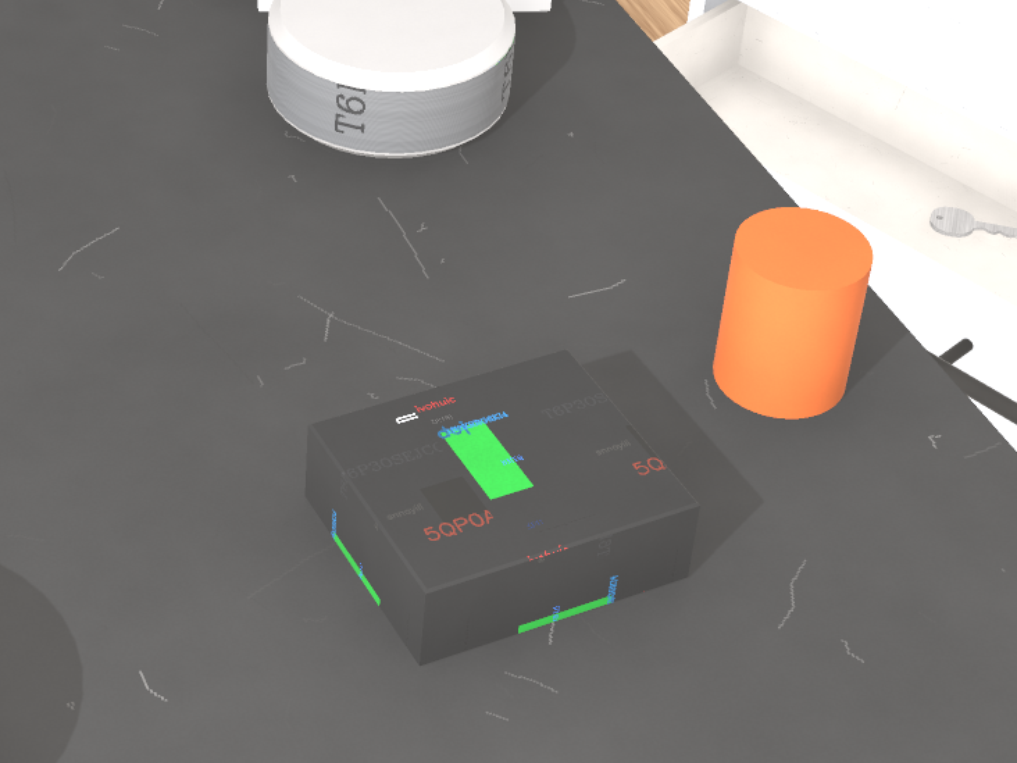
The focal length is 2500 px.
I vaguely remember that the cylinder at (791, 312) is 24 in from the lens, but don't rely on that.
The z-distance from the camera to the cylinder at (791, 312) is 28.4 in.
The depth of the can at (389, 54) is 32.9 in.
